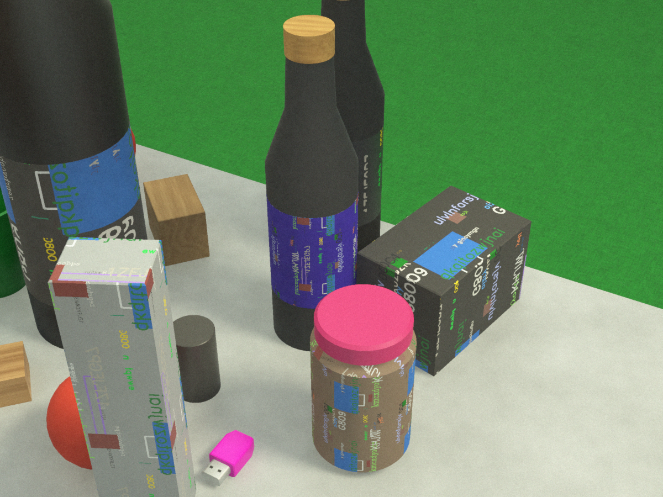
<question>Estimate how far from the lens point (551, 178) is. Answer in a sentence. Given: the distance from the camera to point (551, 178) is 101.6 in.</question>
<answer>It's 101.6 in away.</answer>
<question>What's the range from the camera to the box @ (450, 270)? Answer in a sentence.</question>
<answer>The depth is 30 in.</answer>
